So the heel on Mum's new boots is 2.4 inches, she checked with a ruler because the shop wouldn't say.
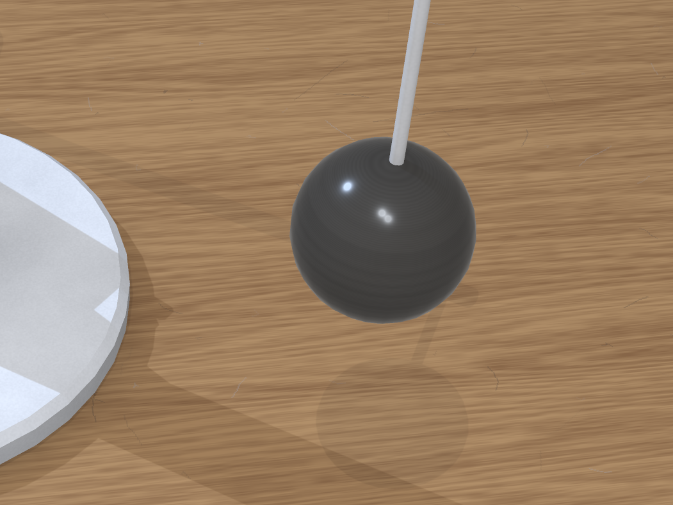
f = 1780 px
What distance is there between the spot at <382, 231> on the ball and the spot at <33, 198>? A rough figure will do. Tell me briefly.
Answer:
That's roughly 10 inches.
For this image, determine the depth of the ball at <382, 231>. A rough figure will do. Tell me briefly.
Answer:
Roughly 15 inches from the viewpoint.
